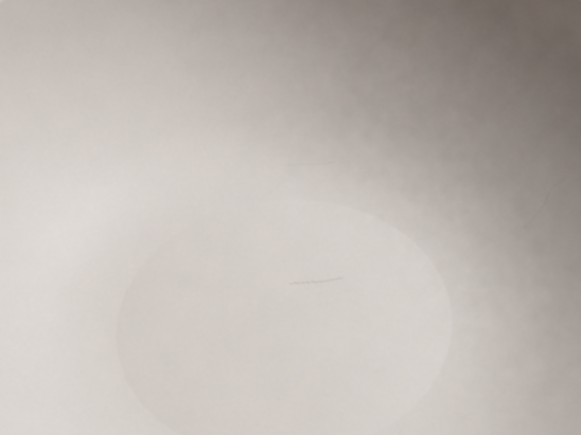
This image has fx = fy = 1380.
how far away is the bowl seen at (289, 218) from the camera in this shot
31.3 cm

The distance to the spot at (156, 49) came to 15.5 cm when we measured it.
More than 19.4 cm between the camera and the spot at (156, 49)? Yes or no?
no

